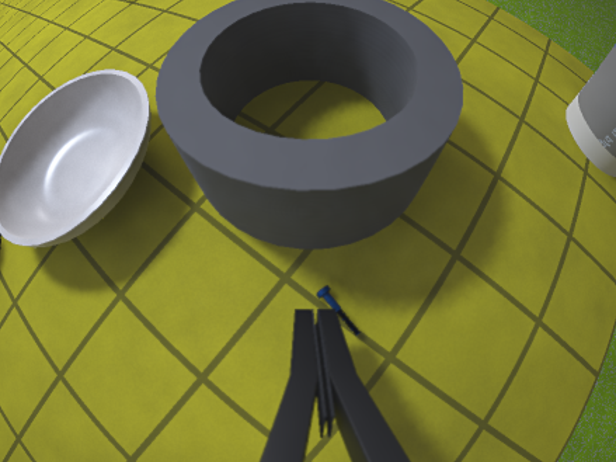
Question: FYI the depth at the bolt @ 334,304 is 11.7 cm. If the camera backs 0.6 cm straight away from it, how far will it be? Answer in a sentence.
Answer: It works out to 12.3 cm.

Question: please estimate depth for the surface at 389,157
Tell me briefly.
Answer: 8.8 cm.

